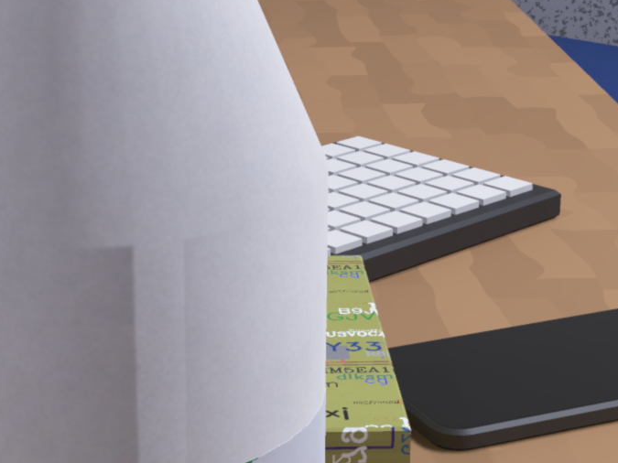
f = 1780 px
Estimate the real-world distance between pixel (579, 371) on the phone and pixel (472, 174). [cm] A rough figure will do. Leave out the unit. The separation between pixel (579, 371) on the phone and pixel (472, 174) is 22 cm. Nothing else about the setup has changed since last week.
22
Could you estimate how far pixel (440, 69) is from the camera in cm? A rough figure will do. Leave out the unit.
114
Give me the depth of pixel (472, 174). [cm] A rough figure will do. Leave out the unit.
86
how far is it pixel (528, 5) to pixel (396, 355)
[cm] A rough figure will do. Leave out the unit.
382
